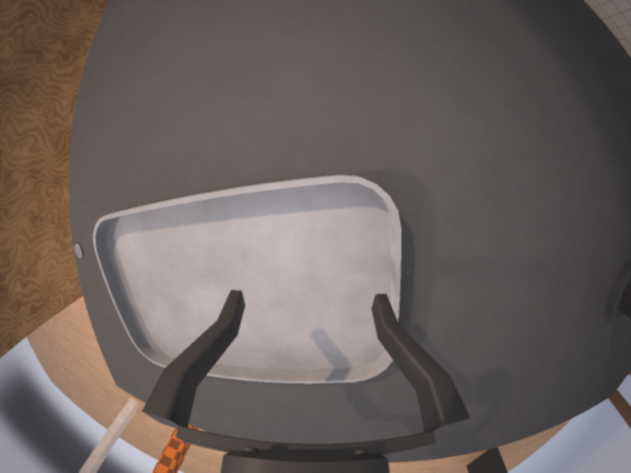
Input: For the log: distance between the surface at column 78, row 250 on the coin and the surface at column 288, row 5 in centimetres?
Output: About 32 cm.
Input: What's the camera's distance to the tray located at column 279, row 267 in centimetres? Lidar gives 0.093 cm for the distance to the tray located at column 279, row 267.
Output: Roughly 17.1 cm. The 0.093 cm figure must have the wrong number or unit.
